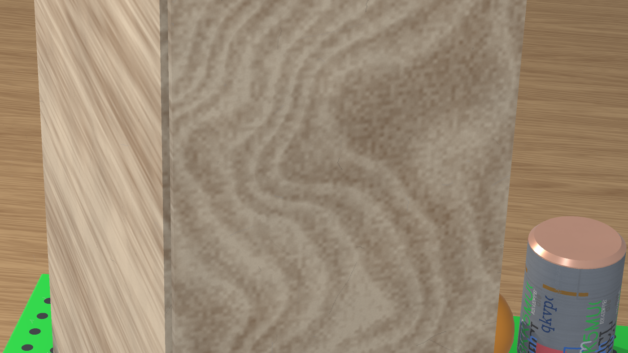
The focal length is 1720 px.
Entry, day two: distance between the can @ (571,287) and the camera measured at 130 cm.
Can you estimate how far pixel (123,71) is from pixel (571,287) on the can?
56.9 cm
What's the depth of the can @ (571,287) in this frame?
130 cm
